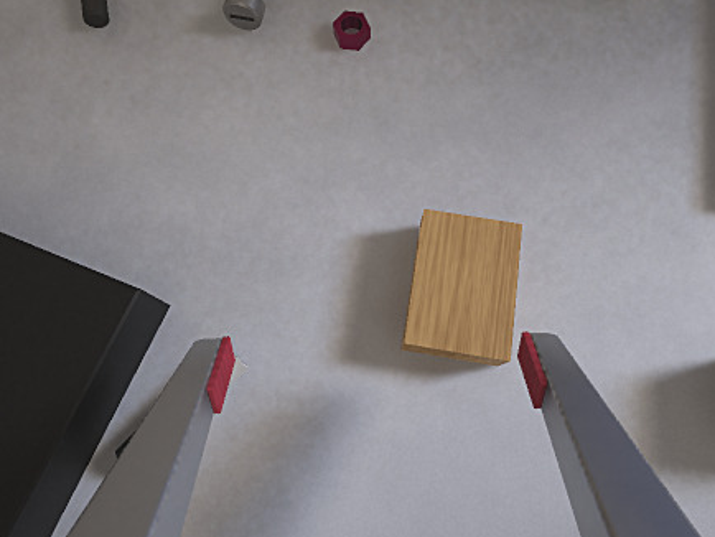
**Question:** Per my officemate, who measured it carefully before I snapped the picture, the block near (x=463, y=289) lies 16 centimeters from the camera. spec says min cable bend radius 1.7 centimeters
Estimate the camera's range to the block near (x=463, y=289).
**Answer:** You said it's 16 centimeters.

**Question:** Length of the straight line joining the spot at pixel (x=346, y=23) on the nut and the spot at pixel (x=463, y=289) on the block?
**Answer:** It comes to 11.6 centimeters.

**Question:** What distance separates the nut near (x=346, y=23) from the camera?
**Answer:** It's 20.2 centimeters away.

